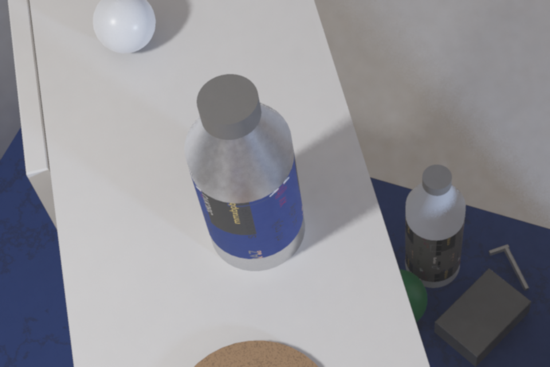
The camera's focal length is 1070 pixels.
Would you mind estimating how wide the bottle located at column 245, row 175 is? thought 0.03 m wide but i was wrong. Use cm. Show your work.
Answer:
Distance from the camera: about 54.8 cm
Opposite edges: (192, 181), (296, 163)
Apparent size = sqrt((296 - 192)^2 + (181 - 163)^2) = 106 px
Actual size = distance from the camera * apparent size / focal length = 54.8 * 106 / 1070 = 5.4 cm
